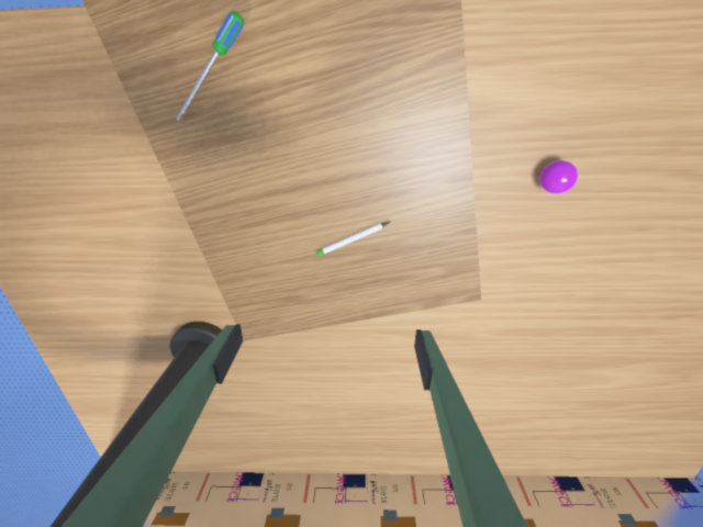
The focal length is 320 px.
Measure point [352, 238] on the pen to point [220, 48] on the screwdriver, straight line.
24.5 cm.
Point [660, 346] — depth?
48.5 cm.
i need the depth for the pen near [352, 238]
41.6 cm.
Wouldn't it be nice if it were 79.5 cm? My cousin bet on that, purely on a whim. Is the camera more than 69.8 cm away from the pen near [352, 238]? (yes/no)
No.
